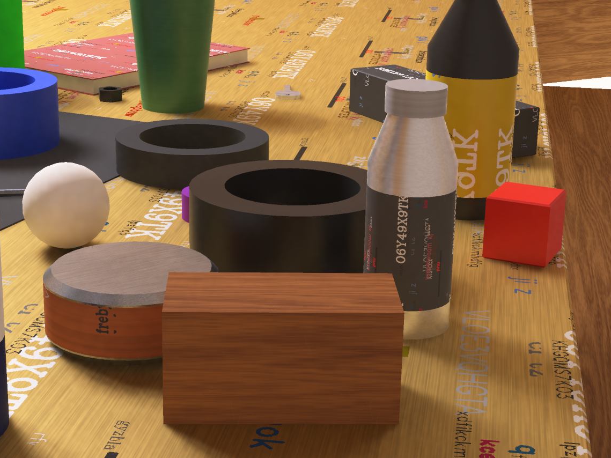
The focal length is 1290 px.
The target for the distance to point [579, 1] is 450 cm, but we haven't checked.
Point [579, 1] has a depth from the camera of 528 cm.
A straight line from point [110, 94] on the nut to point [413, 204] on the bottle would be 57.8 cm long.
